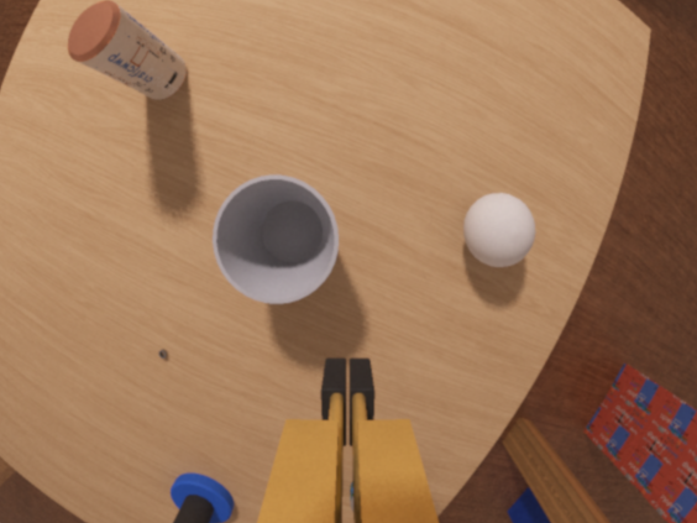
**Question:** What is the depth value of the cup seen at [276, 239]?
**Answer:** around 32.4 centimeters

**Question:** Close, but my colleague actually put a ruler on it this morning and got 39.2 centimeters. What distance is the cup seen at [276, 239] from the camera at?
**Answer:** 39.2 centimeters

